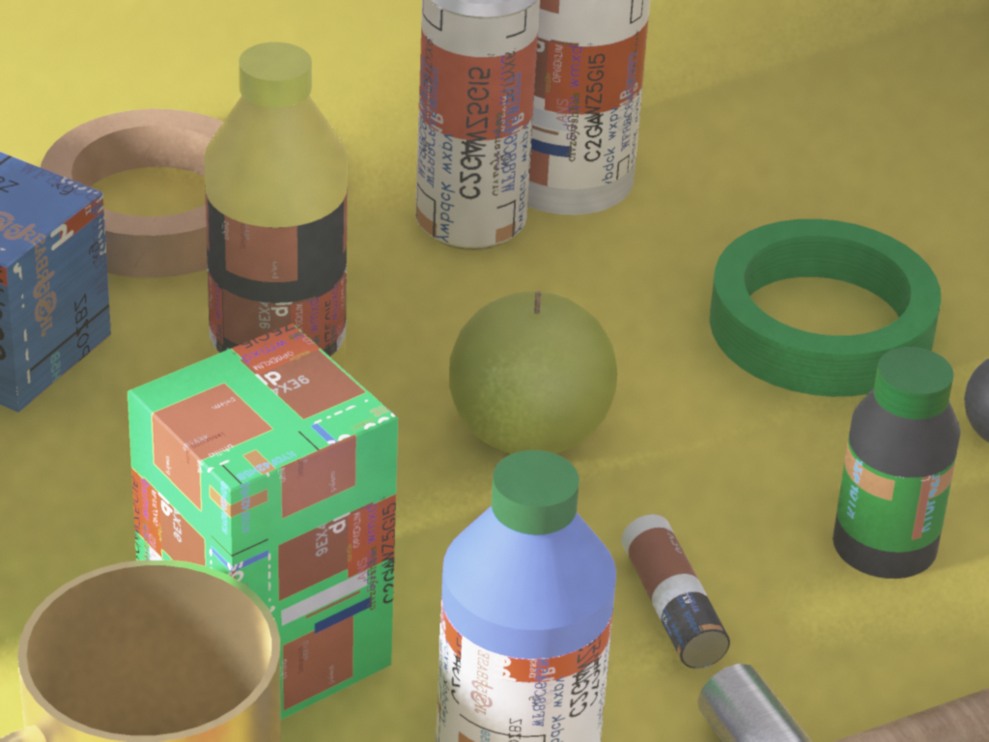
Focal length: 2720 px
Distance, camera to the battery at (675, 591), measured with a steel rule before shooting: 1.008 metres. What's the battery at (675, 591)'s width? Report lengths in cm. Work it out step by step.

Depth ≈ 100.8 cm, as given
Opposite edges: (652, 603), (698, 579)
Apparent span = sqrt((698 - 652)^2 + (603 - 579)^2) = 52 px
Actual span = depth * apparent span / focal length = 100.8 * 52 / 2720 = 1.9 cm
